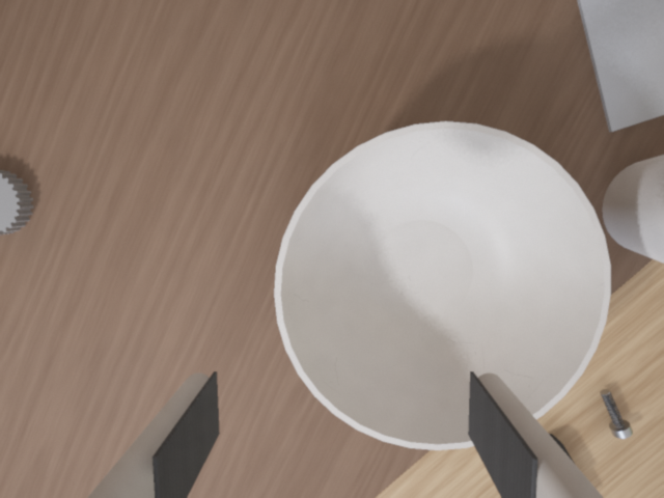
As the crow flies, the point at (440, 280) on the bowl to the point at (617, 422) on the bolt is 5.5 inches.
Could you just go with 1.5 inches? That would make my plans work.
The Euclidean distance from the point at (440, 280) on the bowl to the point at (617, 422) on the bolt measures 5.5 inches.
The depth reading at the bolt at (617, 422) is 10.5 inches.
